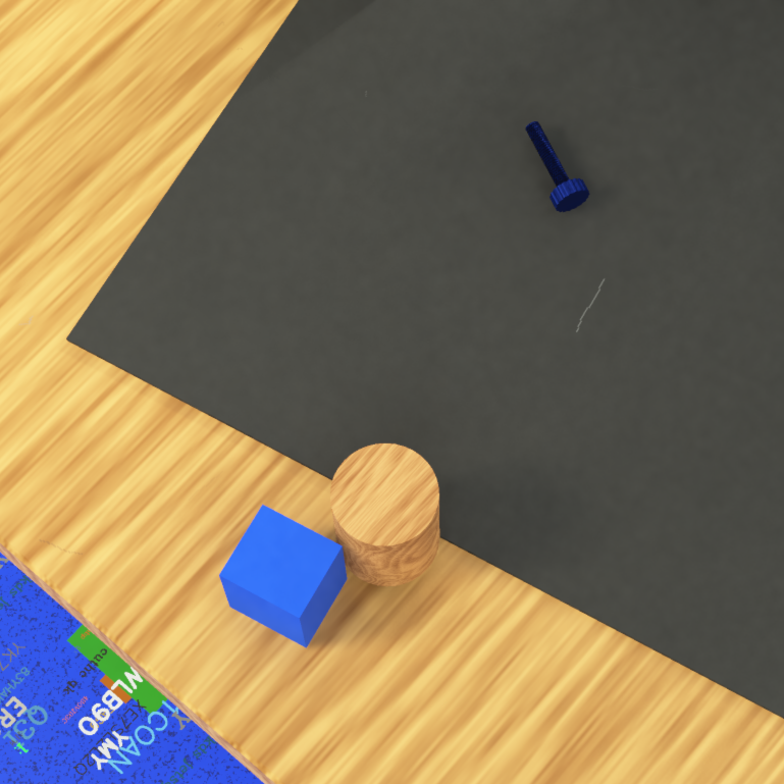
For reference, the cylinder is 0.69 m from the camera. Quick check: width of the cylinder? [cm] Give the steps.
Distance ≈ 69.0 cm (from the question)
Opposite edges: (332, 514), (438, 514)
Size in the image = 438 - 332 = 106 px
Focal length ≈ 2030 px
Physical size = distance × size in the image / focal length = 69.0 × 106 / 2030 = 3.6 cm
